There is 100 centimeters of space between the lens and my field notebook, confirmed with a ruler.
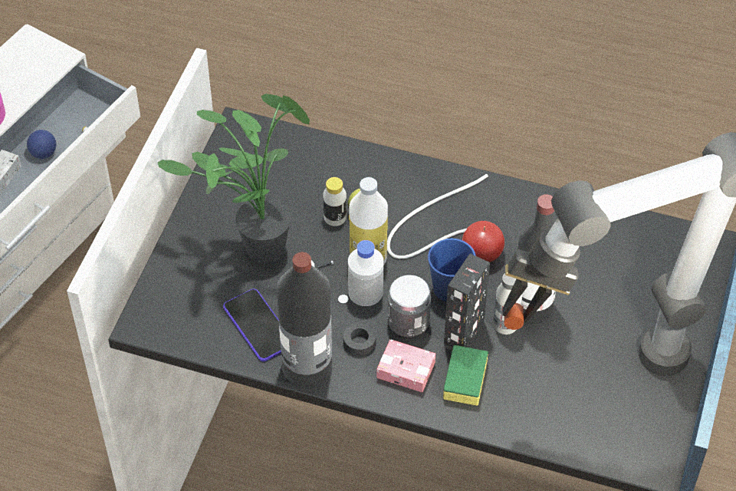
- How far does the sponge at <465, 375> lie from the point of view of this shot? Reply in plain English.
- The distance between the lens and the sponge at <465, 375> is 280 centimeters.
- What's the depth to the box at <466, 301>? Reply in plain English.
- Relative to the camera, the box at <466, 301> sits at a depth of 275 centimeters.
